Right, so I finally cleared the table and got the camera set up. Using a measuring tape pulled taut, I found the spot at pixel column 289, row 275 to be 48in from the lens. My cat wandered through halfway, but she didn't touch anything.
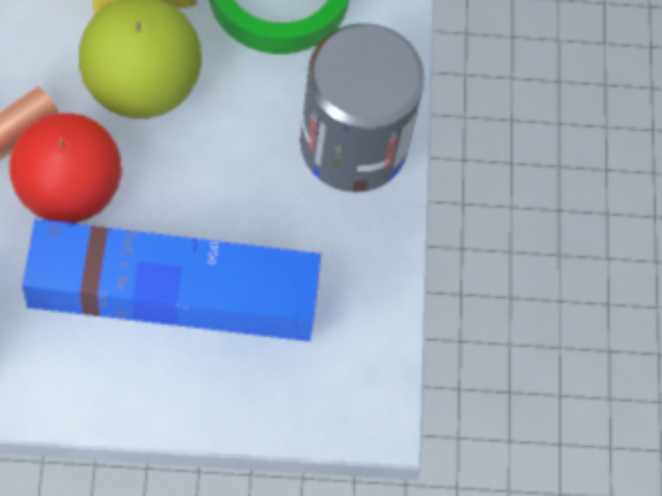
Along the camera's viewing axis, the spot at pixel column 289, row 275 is 48in out.
